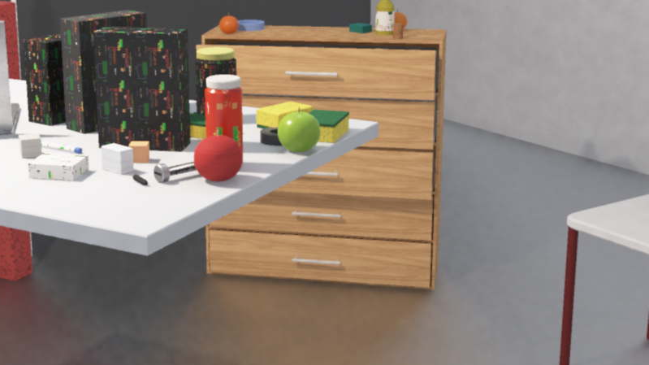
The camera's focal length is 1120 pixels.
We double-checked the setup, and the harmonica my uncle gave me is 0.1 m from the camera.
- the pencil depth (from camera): 2.02 m
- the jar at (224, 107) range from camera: 1.85 m
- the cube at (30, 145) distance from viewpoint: 1.97 m
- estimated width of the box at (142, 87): 0.17 m
